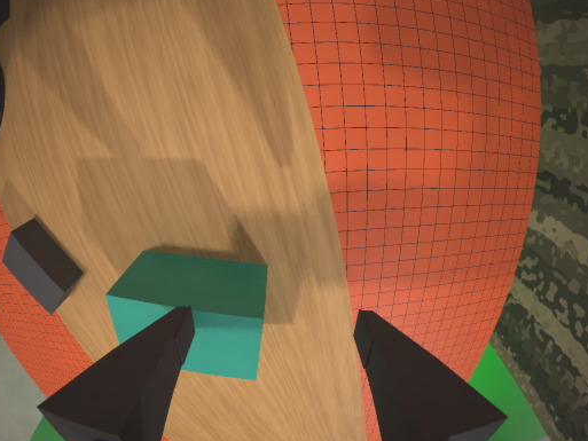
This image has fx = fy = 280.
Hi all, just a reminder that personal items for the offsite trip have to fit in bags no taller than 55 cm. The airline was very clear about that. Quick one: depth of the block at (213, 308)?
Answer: Approximately 12.8 cm.
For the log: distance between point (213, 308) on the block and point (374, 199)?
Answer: Estimated: 10.9 cm.
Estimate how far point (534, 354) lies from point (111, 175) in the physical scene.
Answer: 66.6 cm
